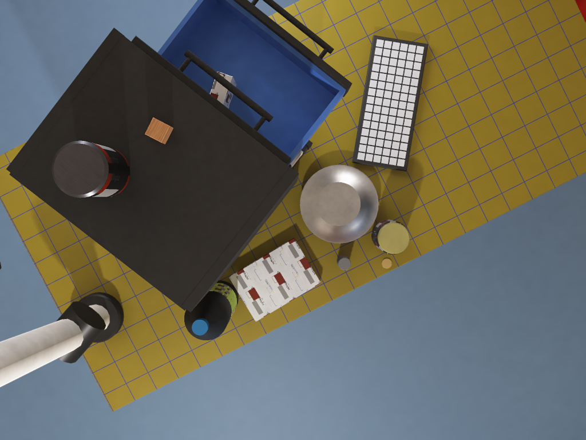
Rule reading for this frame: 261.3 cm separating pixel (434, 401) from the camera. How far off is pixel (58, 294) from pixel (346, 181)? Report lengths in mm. 924 millimeters.
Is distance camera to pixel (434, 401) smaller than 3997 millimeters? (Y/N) Y.
